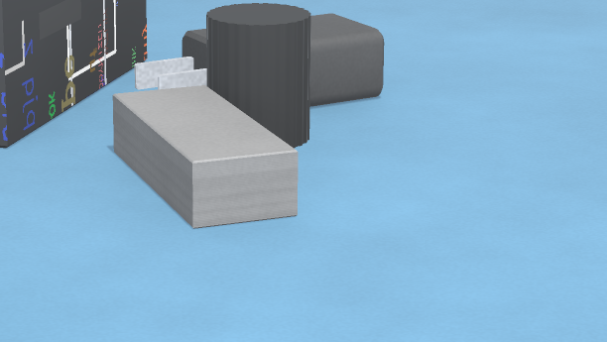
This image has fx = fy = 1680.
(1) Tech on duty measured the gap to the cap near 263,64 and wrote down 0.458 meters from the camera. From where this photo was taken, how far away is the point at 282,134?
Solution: 0.466 meters.
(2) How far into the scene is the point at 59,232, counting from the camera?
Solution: 0.401 meters.
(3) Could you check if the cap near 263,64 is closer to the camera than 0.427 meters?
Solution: No.
